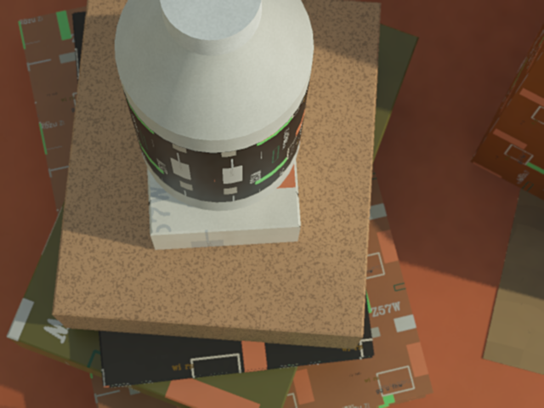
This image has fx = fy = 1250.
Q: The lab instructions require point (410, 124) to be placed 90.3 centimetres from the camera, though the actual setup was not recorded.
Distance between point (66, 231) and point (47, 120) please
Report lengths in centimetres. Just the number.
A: 12.2
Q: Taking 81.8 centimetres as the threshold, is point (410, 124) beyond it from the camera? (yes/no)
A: No
